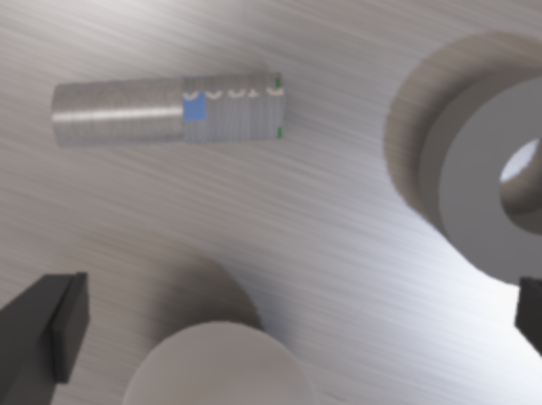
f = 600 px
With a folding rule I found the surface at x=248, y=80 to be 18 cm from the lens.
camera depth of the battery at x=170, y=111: 18 cm
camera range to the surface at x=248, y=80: 18 cm
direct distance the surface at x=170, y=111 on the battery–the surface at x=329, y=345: 11 cm
